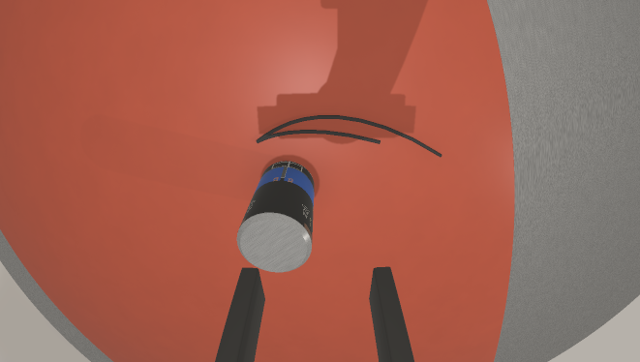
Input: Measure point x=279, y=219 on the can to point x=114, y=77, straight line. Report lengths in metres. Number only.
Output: 0.289
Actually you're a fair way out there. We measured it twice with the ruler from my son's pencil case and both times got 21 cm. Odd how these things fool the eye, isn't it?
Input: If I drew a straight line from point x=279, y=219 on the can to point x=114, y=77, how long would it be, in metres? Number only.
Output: 0.21
